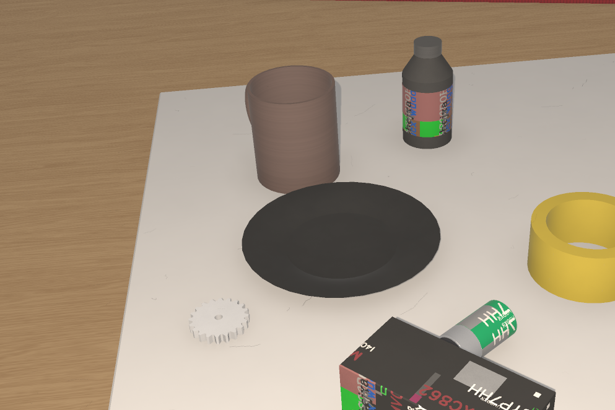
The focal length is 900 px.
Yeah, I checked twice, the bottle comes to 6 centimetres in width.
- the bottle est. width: 6 centimetres
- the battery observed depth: 78 centimetres
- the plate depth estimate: 95 centimetres
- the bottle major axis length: 14 centimetres
